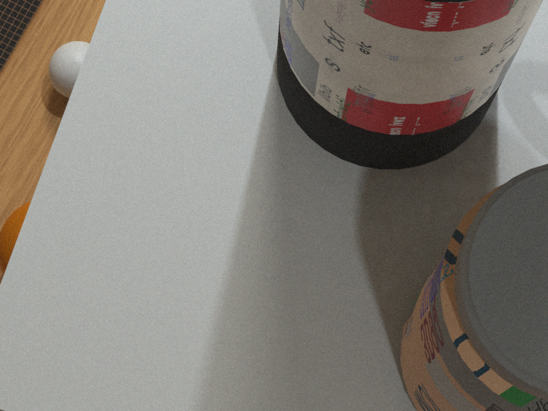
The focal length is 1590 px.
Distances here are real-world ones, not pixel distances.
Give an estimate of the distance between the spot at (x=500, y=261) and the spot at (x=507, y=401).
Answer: About 3.8 cm
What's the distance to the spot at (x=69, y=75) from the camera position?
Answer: About 107 cm
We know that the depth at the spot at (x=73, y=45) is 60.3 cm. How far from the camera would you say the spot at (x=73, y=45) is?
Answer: 60.3 cm
